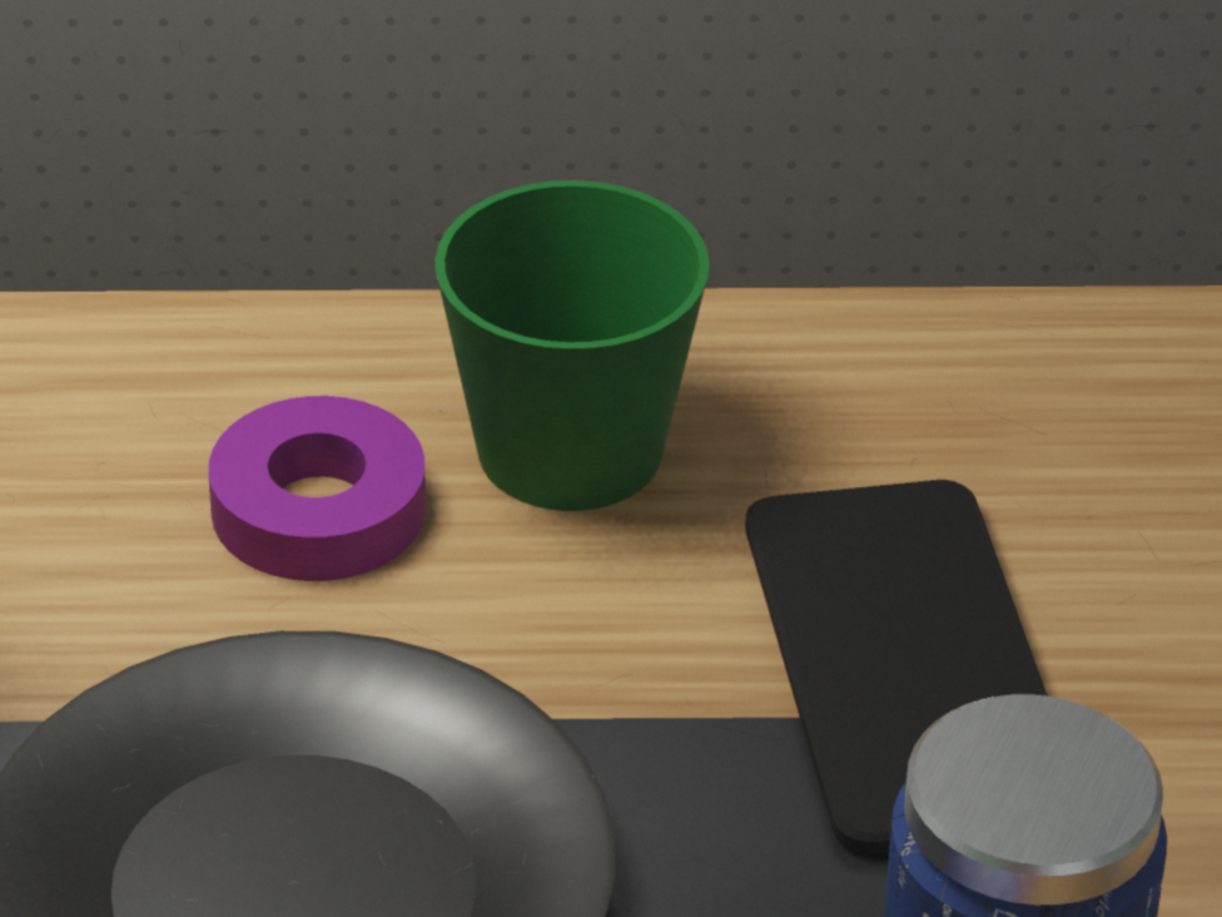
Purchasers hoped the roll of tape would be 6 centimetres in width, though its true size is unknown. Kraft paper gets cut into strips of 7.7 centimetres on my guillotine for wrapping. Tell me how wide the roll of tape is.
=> 6.9 centimetres
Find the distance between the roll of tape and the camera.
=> 128.1 centimetres
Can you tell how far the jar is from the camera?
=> 106.3 centimetres
